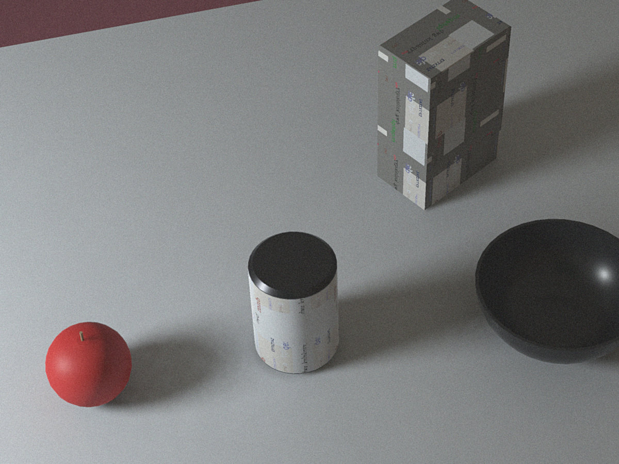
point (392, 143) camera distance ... 129.9 centimetres
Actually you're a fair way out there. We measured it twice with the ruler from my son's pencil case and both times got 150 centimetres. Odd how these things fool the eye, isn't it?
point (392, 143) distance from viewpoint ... 150 centimetres
